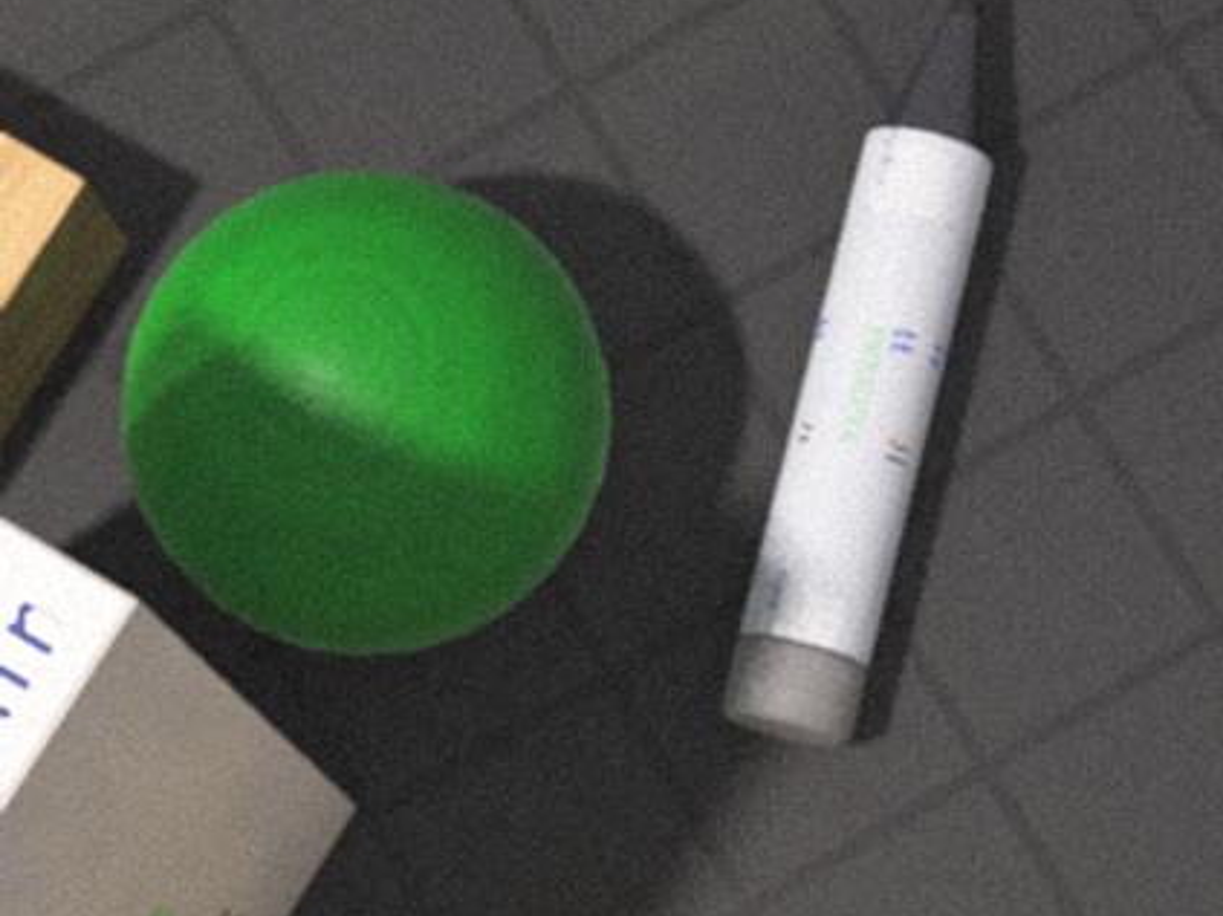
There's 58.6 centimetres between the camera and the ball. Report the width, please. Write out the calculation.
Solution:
Depth = 58.6 cm (your figure)
Opposite edges: (122, 413), (608, 413)
Span in pixels = 608 - 122 = 486 px
Focal length: about 4000 px
Real span = depth * span in pixels / focal length = 58.6 * 486 / 4000 = 7.1 cm
